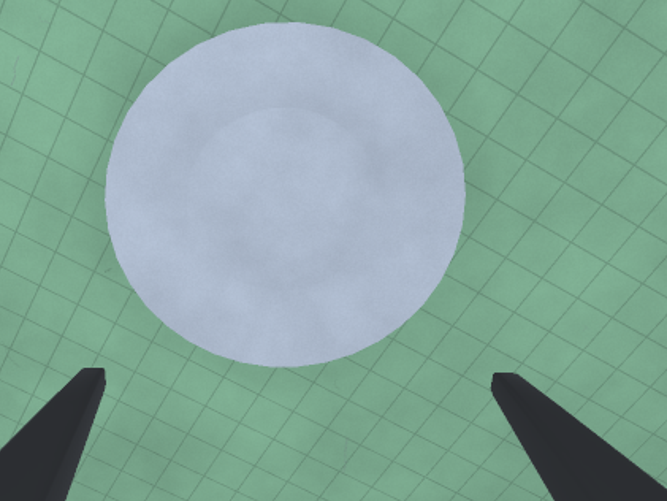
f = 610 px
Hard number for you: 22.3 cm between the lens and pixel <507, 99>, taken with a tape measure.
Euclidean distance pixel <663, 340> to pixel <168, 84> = 21.6 cm
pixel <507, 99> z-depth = 22.3 cm
